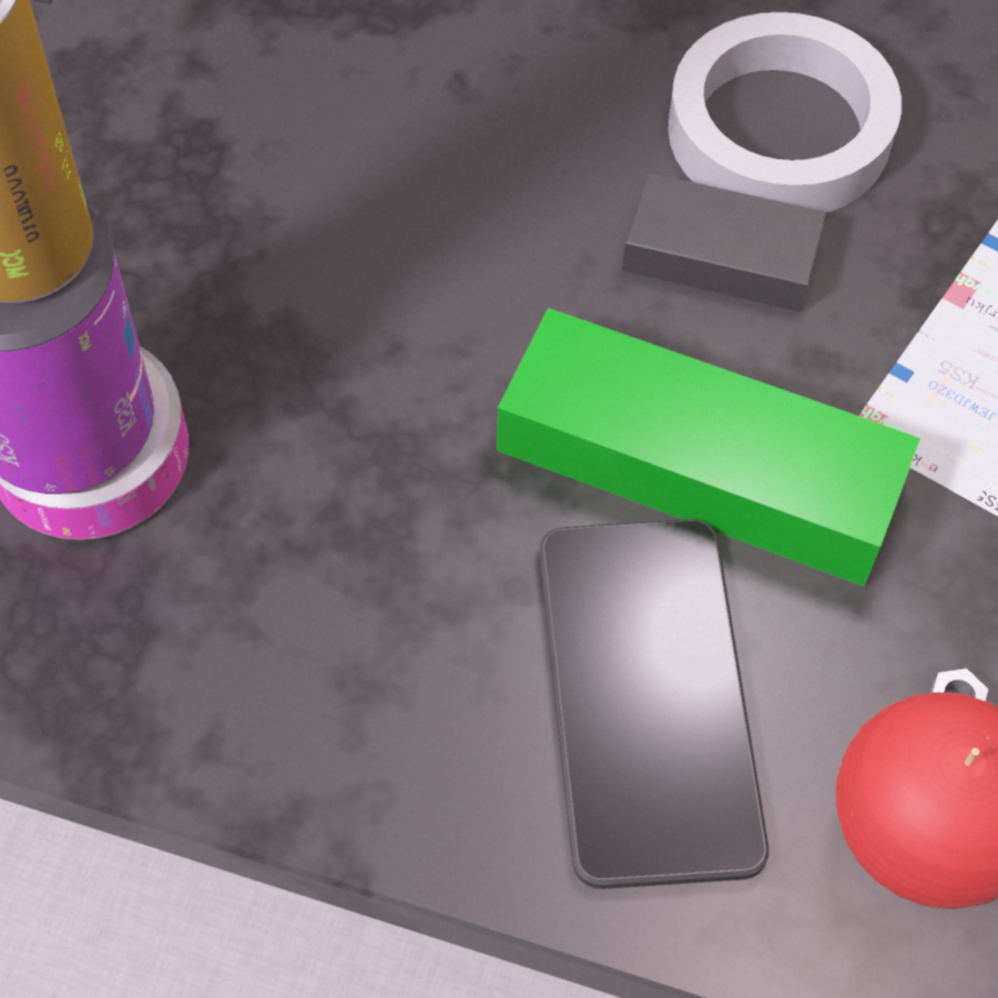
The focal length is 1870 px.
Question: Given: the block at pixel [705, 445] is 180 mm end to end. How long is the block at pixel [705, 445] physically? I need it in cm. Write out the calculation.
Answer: Real size ≈ 18.0 cm (from the question)
There's nothing to calculate: the length is 18.0 cm.
